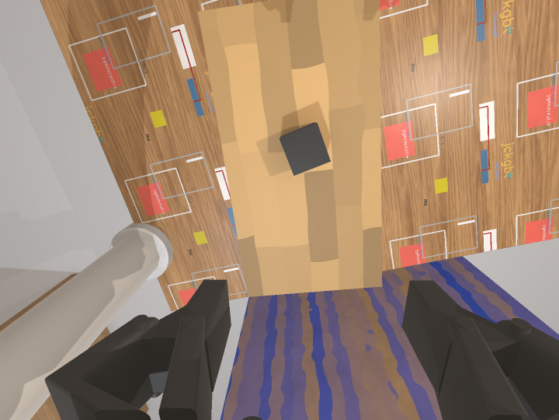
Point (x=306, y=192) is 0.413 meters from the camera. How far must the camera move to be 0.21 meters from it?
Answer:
0.203 meters
